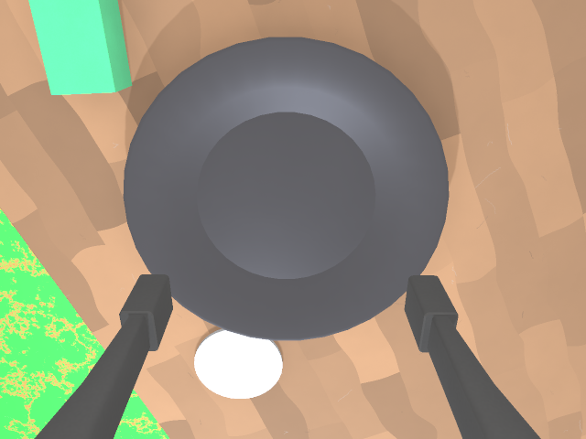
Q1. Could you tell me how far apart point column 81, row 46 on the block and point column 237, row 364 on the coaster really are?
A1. 0.317 m

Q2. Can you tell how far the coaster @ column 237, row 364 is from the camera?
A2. 0.463 m

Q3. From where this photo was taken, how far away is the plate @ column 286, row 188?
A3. 0.389 m

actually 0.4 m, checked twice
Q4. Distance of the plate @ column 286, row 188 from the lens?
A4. 0.4 m

